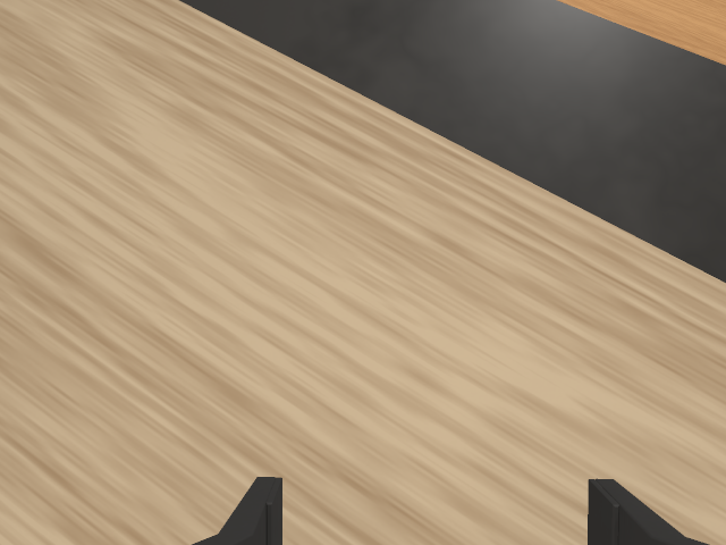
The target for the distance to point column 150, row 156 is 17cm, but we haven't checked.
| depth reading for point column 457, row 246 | 18cm |
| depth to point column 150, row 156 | 19cm |
